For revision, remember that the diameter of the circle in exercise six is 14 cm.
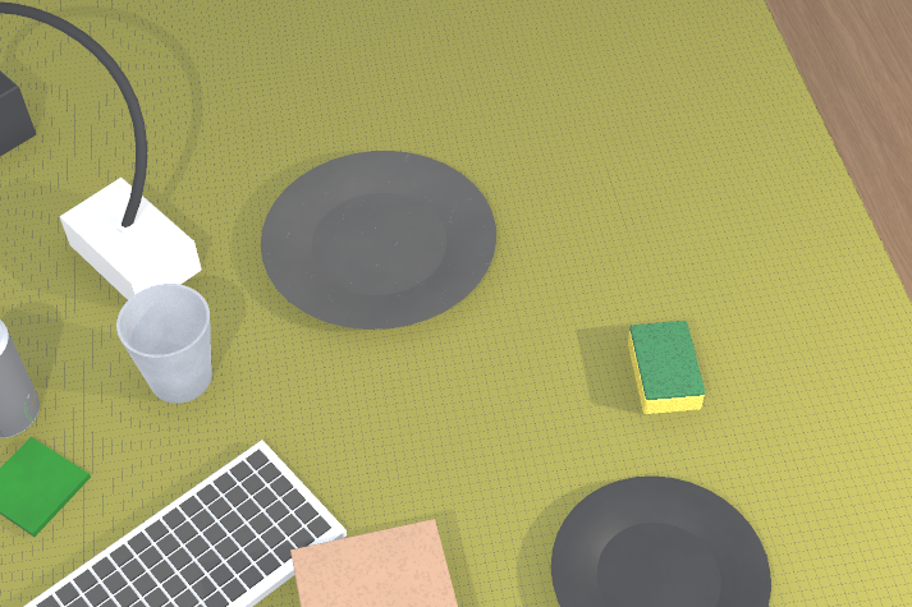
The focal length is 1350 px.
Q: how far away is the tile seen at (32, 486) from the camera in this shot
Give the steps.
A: Real size ~ 7.6 cm
Endpoints: (3, 516), (60, 455)
Apparent size = sqrt((60 - 3)**2 + (516 - 455)**2) = 83 px
Distance from the camera = focal length * real size / apparent size = 1350 * 7.6 / 83 = 123.6 cm
